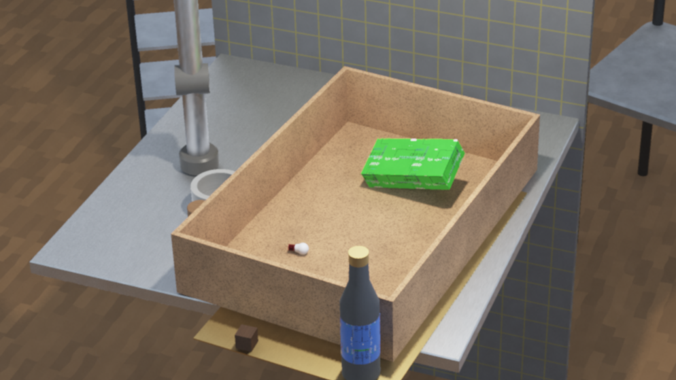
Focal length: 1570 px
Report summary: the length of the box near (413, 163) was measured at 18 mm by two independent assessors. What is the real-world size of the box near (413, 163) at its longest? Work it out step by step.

18 mm can't be right, so I'll go by the picture.
Depth ~ 280.7 cm
Opposite edges: (366, 162), (460, 164)
Span in the image = sqrt((460 - 366)**2 + (164 - 162)**2) = 94 px
Actual span = depth * span in the image / focal length = 280.7 * 94 / 1570 = 16.8 cm
